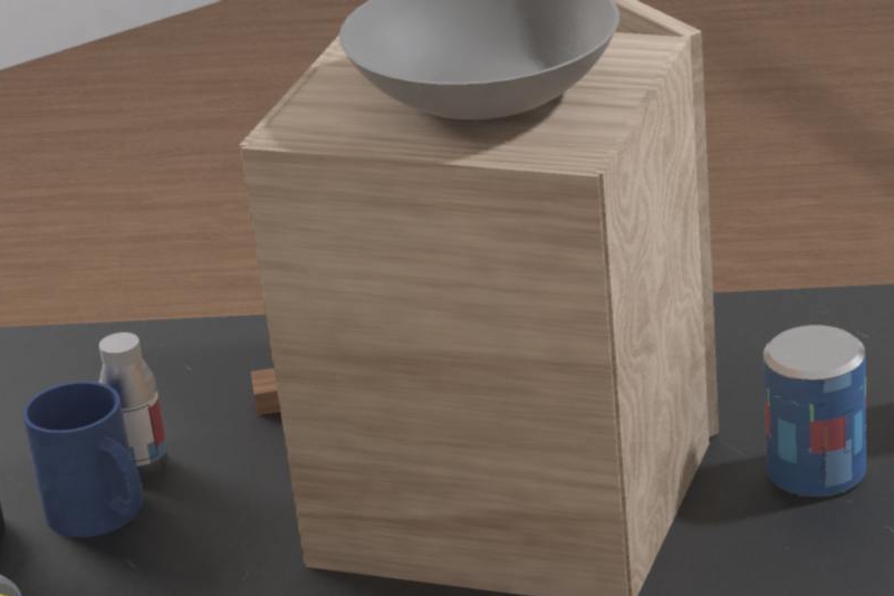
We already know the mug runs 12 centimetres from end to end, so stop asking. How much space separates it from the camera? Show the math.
Actual size = 12.0 cm, as given
Opposite edges: (66, 383), (100, 534)
Size in the image = sqrt((100 - 66)**2 + (534 - 383)**2) = 155 px
Focal length ~ 2530 px
Depth = focal length * actual size / size in the image = 2530 * 12.0 / 155 = 195.9 cm
